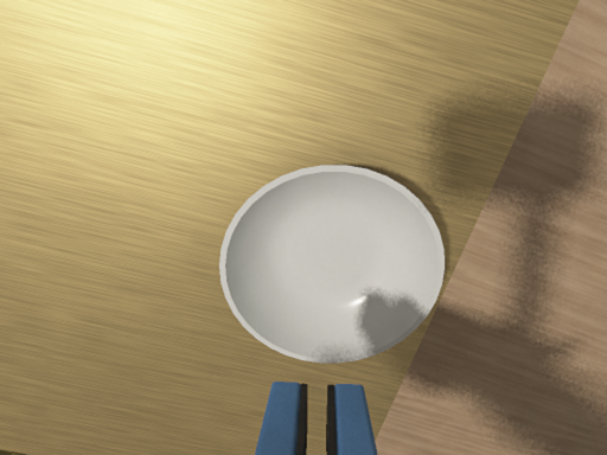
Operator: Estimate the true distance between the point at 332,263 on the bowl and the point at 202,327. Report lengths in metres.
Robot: 0.093 m.
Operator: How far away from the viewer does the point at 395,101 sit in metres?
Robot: 0.191 m.
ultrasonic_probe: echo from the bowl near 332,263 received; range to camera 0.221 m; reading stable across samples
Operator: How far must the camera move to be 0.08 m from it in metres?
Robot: 0.141 m.
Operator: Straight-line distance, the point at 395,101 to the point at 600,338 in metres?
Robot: 0.197 m.
